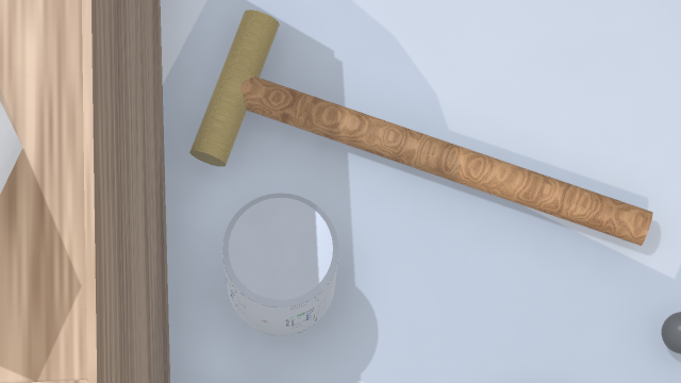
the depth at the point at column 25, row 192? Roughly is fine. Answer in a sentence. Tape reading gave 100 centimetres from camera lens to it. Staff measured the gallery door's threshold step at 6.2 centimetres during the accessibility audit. I'll go with the given 100 centimetres.
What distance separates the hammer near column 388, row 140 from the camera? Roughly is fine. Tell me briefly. Depth: 171 centimetres.
